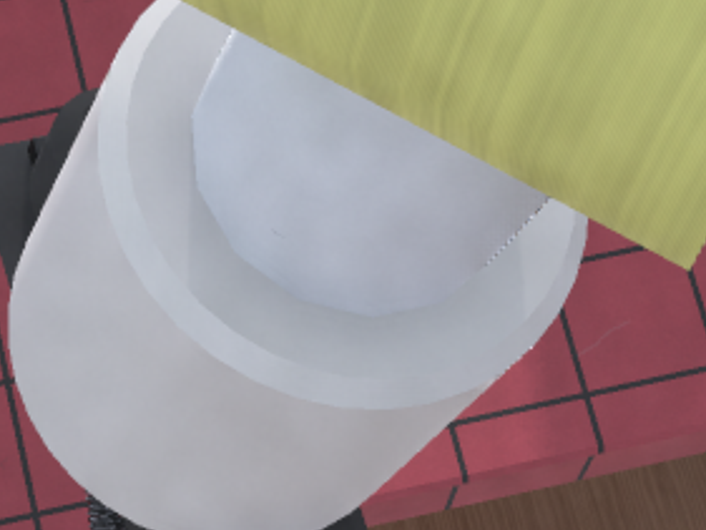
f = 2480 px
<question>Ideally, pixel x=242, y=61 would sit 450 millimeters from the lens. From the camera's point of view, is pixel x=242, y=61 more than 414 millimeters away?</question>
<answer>no</answer>
